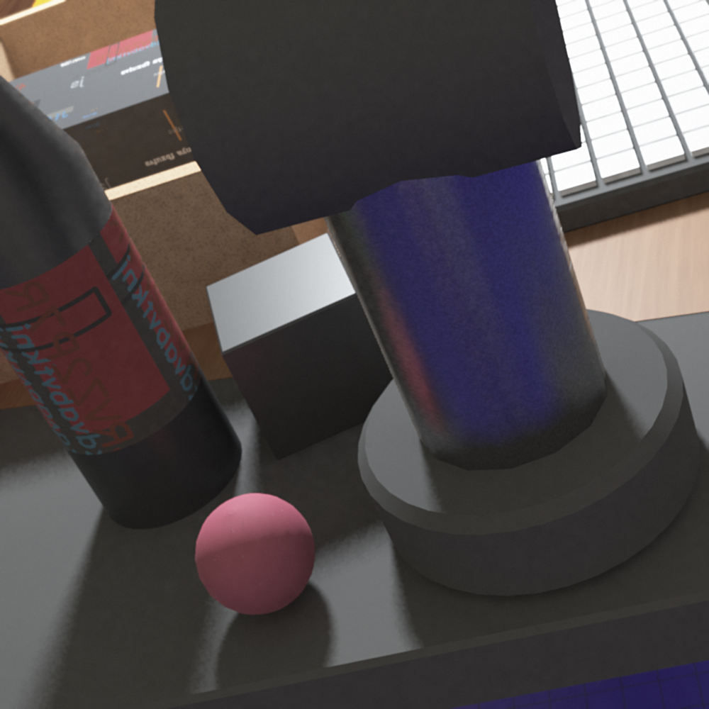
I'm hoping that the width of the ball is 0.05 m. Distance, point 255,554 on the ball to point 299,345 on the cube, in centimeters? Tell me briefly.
My estimate is 9.3 cm.

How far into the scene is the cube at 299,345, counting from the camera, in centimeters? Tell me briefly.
It's roughly 44.2 cm from the lens.

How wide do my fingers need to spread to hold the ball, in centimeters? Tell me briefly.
It measures about 3.8 cm.

